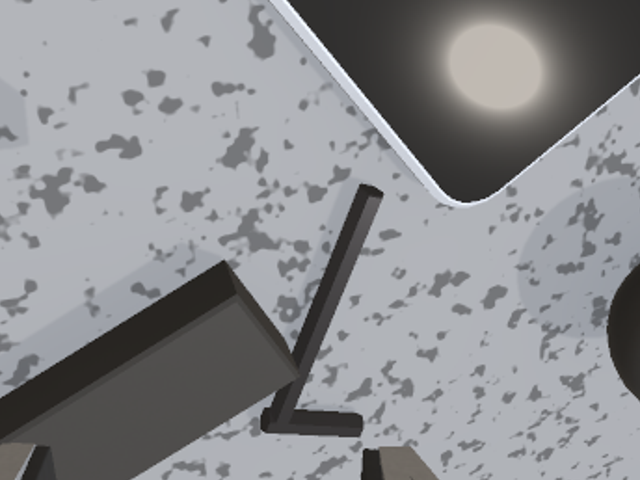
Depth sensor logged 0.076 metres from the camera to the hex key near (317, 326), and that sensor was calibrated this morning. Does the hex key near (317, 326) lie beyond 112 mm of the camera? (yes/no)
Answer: No.
